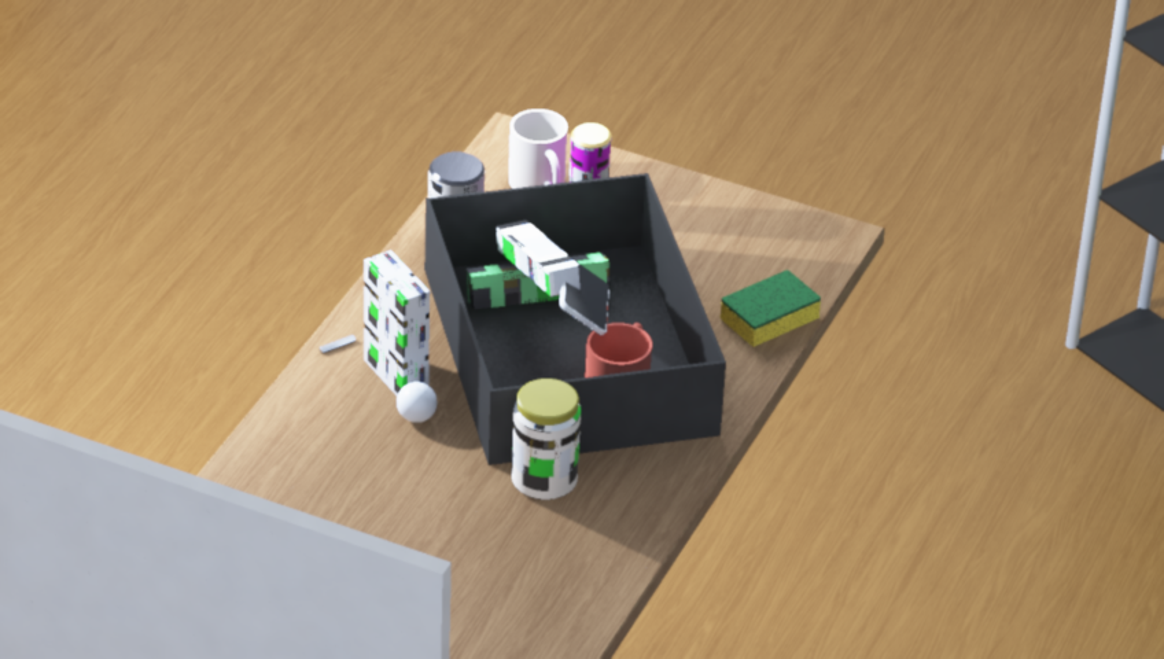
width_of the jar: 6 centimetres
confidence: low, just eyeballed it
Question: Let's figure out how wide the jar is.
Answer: roughly 8 centimetres

